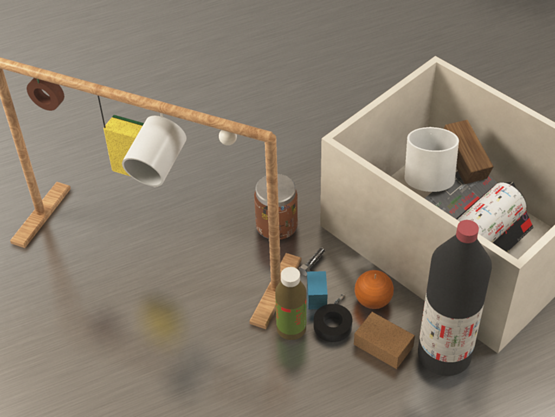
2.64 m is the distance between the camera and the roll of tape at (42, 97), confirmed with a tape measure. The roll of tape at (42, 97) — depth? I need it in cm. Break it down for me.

Depth = 264.0 cm (your figure)
Answer: 264.0 cm
